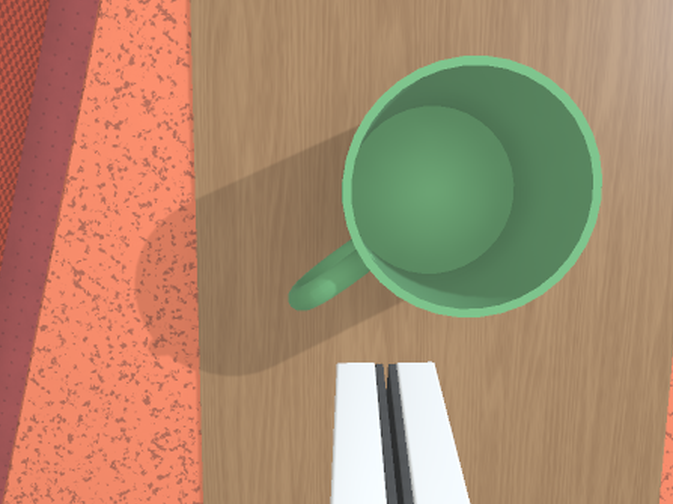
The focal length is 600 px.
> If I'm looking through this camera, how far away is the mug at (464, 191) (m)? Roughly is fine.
0.3 m
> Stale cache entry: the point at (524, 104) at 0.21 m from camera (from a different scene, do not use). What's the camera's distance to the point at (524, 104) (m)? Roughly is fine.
0.23 m
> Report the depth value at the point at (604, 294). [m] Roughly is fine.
0.31 m
